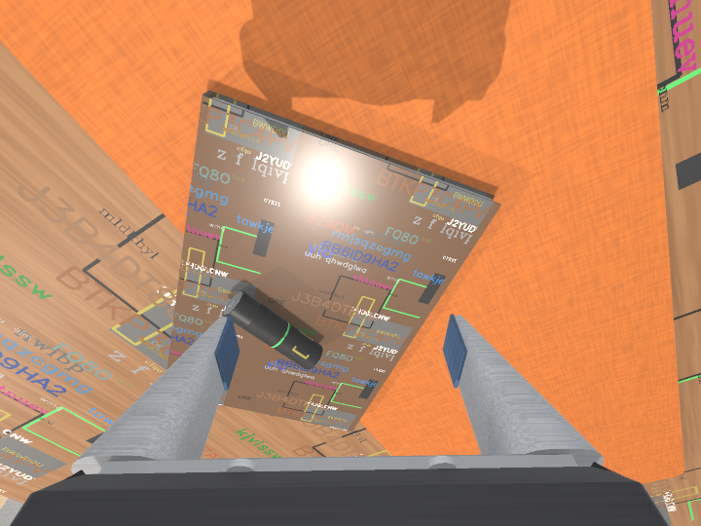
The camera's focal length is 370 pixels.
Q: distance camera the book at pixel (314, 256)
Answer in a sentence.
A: The depth is 8.2 inches.
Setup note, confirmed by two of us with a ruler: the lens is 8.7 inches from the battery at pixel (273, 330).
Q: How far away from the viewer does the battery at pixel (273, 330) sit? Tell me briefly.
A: 8.7 inches from the camera.
